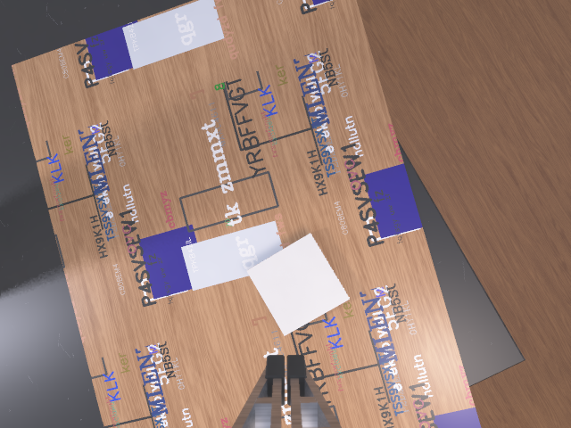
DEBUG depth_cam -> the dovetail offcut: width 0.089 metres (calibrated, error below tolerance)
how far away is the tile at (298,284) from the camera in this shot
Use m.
Roughly 0.349 metres

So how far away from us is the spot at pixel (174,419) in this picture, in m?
Roughly 0.372 metres

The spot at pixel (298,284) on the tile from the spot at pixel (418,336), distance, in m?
Roughly 0.129 metres

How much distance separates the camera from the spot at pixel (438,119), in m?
Roughly 1.153 metres

